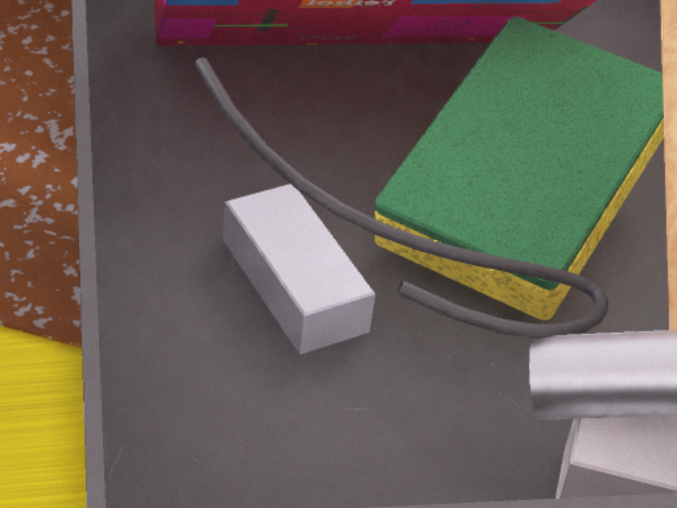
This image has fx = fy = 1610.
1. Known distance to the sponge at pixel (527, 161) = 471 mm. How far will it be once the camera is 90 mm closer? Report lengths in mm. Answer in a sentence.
That comes to 381 mm.
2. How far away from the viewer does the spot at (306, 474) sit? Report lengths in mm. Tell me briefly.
419 mm.
